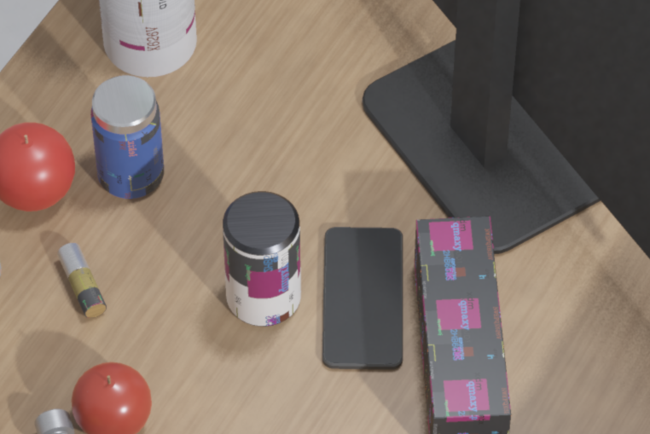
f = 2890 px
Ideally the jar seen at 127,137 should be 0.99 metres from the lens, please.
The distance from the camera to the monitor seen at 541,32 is 2.45 metres.
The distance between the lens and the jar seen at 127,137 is 2.54 metres.
